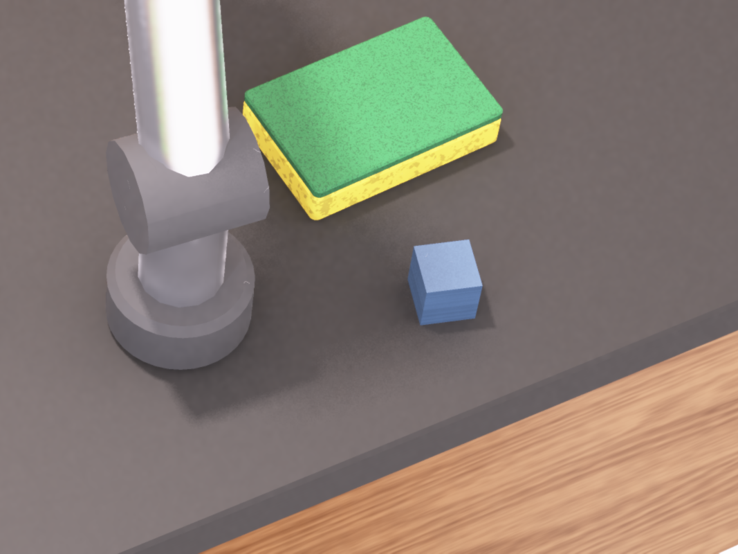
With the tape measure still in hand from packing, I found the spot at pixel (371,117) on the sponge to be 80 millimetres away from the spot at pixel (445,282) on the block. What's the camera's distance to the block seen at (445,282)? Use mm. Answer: Approximately 946 millimetres
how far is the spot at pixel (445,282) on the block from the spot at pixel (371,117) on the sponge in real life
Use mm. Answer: 80 millimetres
